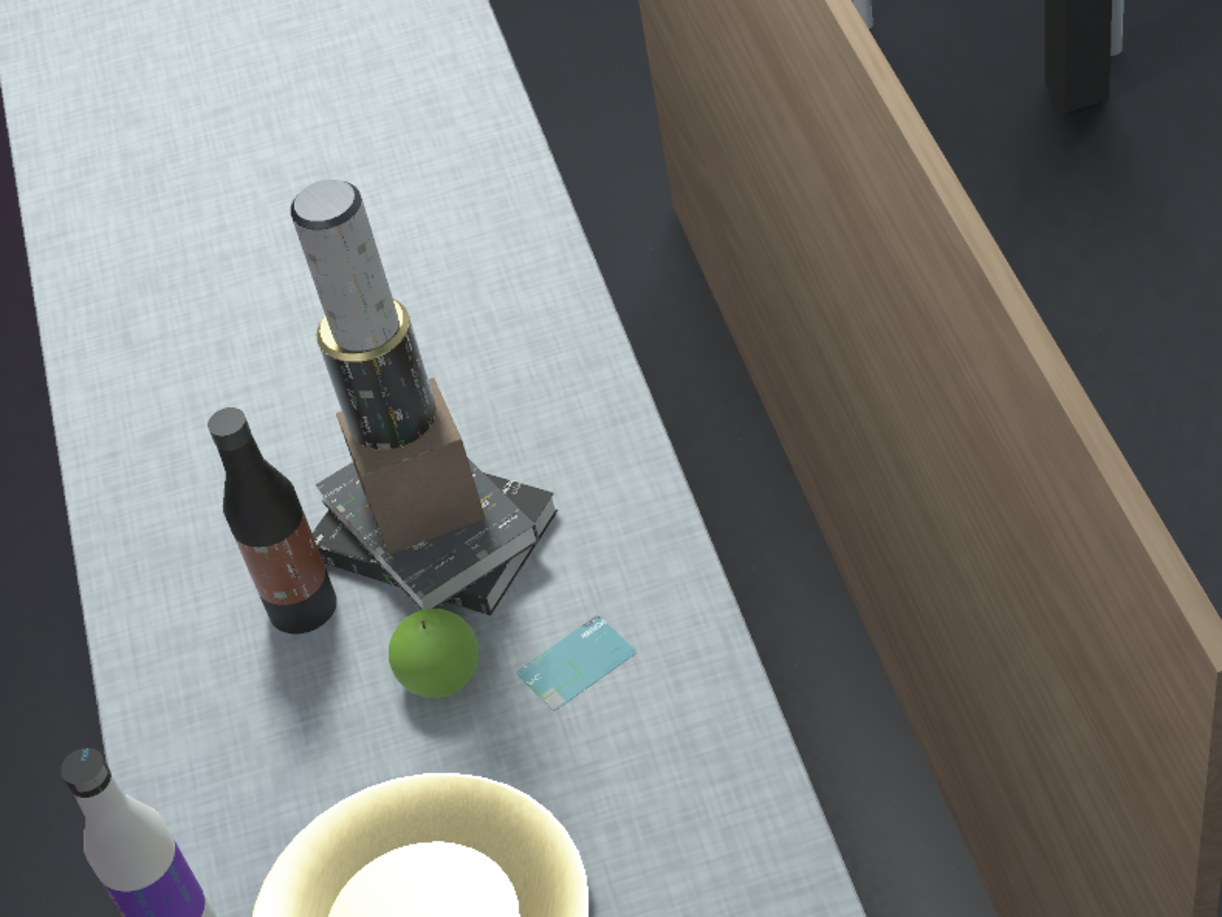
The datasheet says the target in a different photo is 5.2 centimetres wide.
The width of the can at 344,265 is 5 centimetres.
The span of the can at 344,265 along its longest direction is 14 centimetres.
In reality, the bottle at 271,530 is 6 centimetres wide.
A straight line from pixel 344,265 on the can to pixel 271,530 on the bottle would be 25 centimetres long.
